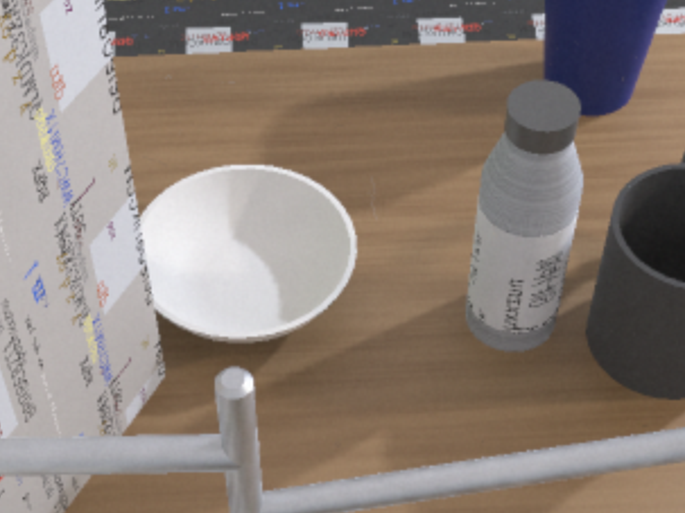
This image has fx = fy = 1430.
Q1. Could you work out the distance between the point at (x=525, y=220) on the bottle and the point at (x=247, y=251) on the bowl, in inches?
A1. ~6.5 inches

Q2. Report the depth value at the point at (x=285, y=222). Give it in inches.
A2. ~28.5 inches

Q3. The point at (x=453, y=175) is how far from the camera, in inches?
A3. ~29.9 inches

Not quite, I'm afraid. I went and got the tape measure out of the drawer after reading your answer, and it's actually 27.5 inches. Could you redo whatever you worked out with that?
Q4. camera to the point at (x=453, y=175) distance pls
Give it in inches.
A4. 27.5 inches

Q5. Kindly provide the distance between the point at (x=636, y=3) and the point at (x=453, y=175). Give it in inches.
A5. ~4.5 inches

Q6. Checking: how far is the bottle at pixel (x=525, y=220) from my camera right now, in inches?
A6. ~22.2 inches

